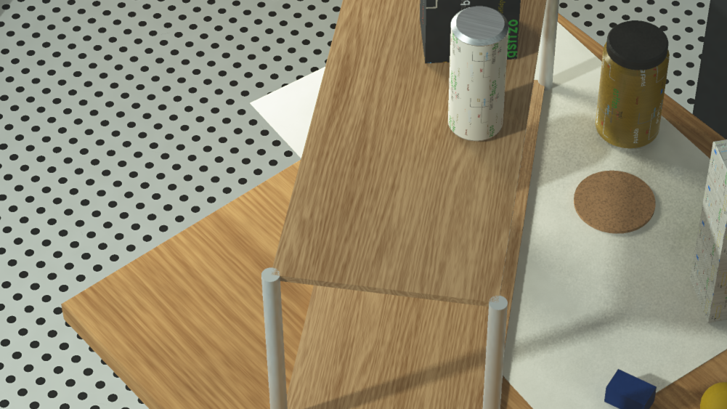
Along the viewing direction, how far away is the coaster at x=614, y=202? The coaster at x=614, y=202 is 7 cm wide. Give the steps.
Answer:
Real span ≈ 7.0 cm (from the question)
Endpoints: (574, 202), (655, 202)
Span in the image = 655 - 574 = 81 px
Focal length ≈ 2030 px
Depth = focal length * real span / span in the image = 2030 * 7.0 / 81 = 175.4 cm
